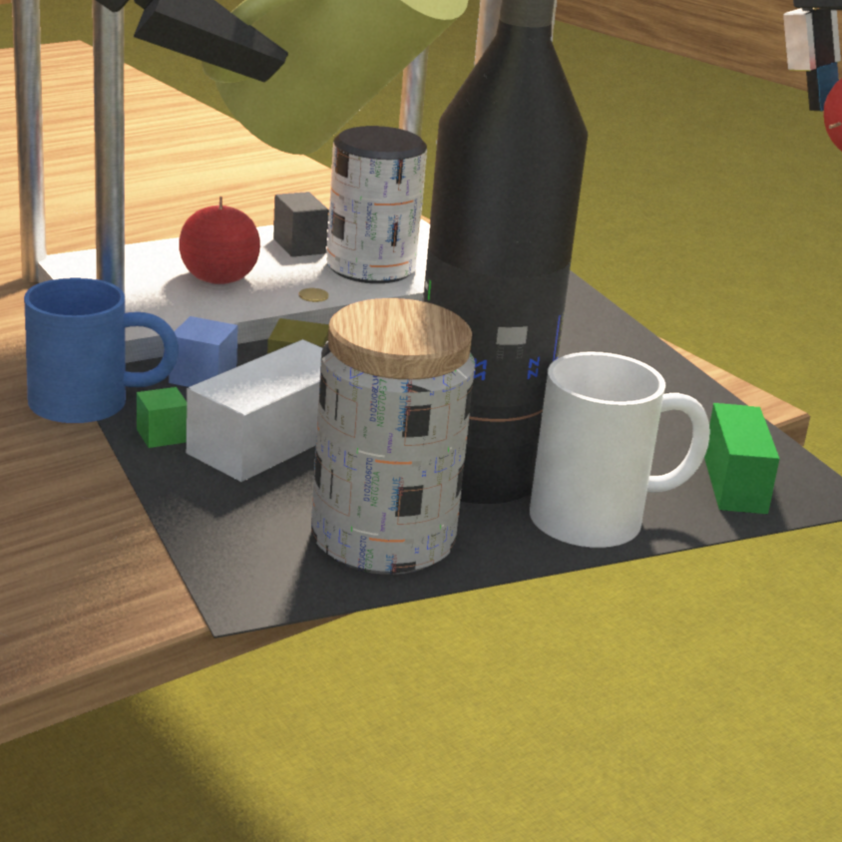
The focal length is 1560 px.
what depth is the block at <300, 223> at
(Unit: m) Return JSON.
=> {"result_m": 1.274}
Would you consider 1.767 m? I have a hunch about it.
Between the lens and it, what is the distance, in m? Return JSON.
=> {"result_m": 1.274}
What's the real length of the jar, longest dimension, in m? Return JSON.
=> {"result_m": 0.159}
